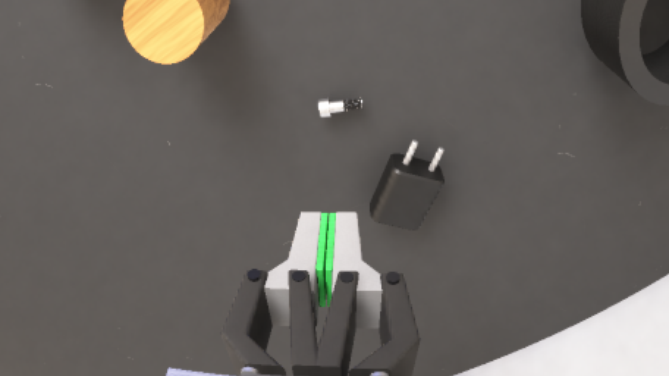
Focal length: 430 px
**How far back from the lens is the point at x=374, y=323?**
14.9 cm.

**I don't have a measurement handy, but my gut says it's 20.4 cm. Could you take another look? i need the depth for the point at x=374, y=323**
14.9 cm.

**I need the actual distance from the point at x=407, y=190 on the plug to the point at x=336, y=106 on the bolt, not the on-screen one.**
7.4 cm.

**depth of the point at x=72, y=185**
33.2 cm.

